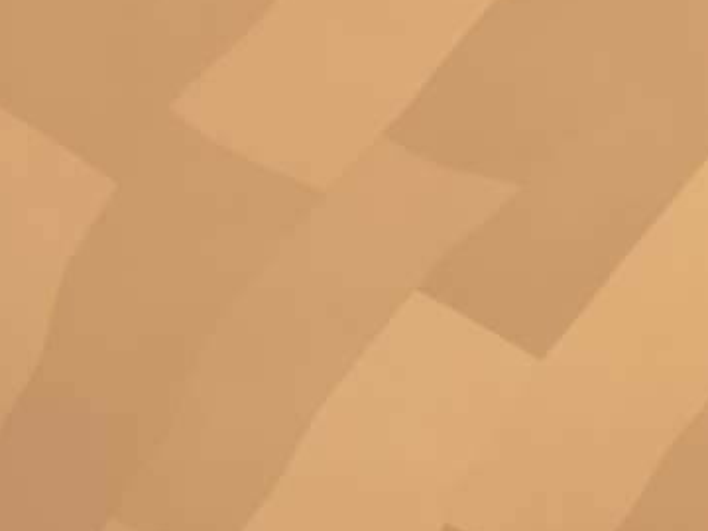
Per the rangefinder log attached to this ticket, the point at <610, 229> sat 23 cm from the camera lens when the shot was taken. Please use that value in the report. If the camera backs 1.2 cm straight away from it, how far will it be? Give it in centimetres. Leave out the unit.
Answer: 24.2
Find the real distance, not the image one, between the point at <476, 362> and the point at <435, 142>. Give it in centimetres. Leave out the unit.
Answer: 4.9
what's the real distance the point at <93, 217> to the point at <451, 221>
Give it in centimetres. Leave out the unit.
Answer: 6.7
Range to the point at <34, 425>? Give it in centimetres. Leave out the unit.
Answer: 24
